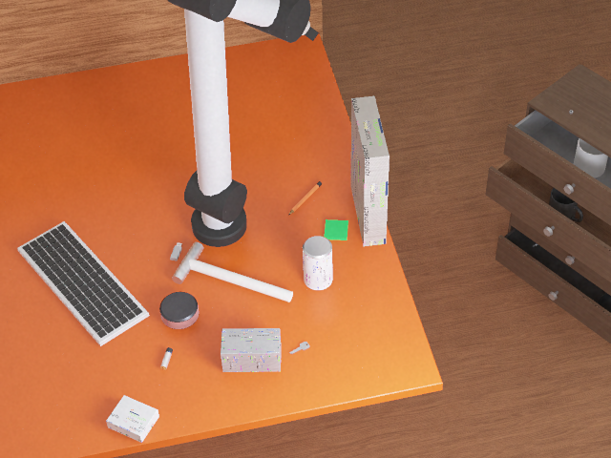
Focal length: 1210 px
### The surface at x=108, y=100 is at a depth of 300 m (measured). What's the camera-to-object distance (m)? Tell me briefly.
About 3.19 m, going by the photo. Is 300 m a typo?

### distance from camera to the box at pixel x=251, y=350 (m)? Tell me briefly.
Around 2.57 m.

